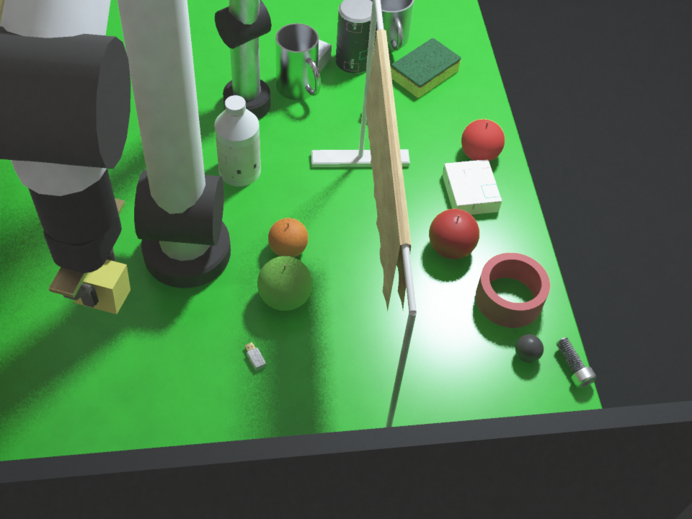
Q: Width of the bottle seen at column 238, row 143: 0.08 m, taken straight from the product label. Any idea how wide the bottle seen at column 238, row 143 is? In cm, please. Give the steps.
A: Physical size ≈ 8.0 cm, as given
There's nothing to calculate: the width is 8.0 cm.
